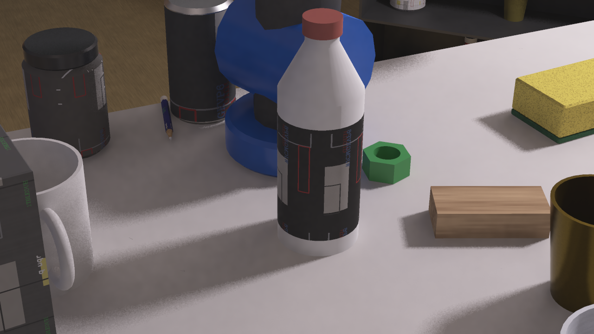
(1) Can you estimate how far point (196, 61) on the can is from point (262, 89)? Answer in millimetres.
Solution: 98 mm
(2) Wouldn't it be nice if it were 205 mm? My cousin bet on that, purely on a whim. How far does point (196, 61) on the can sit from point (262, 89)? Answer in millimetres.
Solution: 98 mm
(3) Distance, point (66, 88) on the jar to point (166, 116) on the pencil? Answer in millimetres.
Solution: 131 mm
